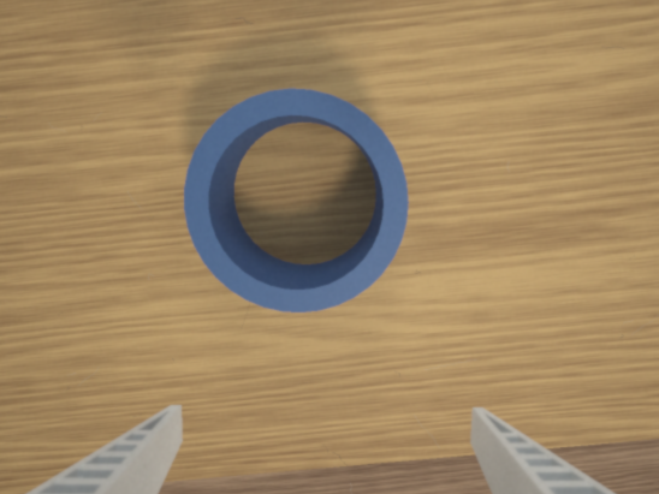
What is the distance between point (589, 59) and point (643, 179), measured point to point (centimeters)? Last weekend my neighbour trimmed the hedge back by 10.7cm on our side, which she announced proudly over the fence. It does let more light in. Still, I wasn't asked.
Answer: 6.9
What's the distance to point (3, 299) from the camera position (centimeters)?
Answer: 26.6
